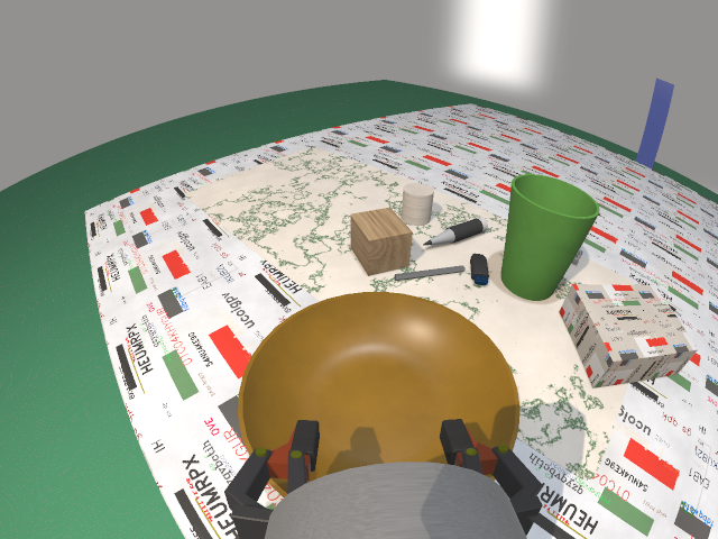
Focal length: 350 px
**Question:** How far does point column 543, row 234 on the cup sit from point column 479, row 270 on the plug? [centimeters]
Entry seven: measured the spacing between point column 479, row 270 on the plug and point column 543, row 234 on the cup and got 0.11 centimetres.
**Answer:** That 0.11 centimetres doesn't fit this picture. I'd estimate 8.7 centimetres.

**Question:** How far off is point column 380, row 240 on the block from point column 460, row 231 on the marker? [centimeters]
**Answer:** 11.4 centimetres.

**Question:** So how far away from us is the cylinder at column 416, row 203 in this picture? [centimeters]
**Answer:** 40.9 centimetres.

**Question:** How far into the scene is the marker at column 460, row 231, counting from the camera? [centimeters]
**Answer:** 38.8 centimetres.

